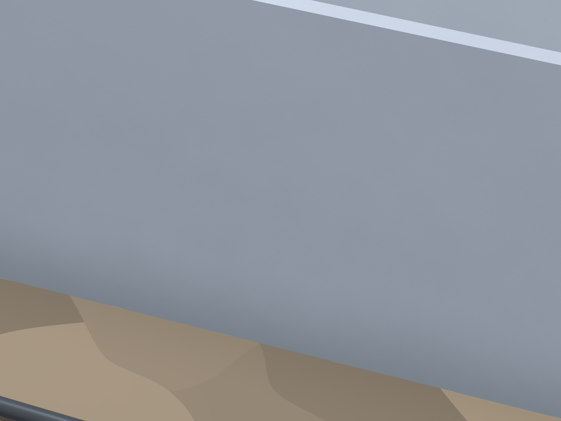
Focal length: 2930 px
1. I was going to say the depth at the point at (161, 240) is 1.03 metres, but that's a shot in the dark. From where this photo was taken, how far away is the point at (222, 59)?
About 1.26 metres.
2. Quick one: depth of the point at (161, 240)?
1.32 metres.
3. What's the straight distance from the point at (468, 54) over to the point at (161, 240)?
Straight line: 0.19 metres.
